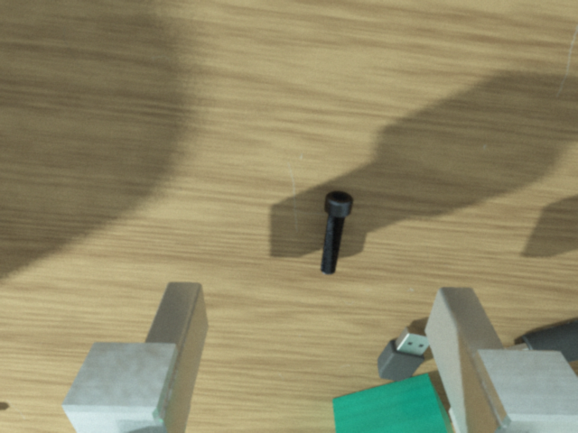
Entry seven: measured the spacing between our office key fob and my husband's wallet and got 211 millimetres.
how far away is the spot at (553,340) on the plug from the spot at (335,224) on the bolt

My estimate is 113 millimetres.

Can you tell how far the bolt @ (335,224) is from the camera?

The camera is 129 millimetres from the bolt @ (335,224).

